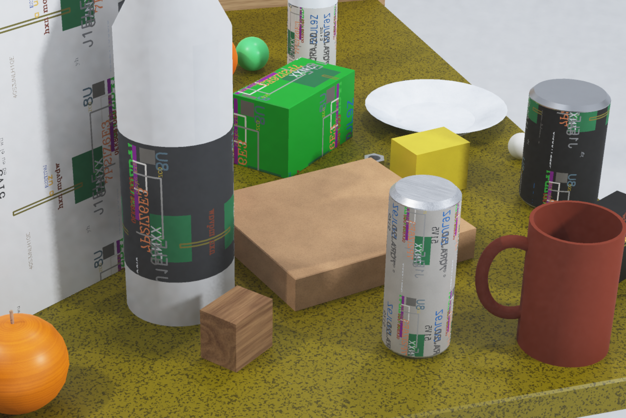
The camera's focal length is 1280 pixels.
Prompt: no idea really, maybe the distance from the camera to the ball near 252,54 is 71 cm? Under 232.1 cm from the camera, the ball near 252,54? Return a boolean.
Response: true

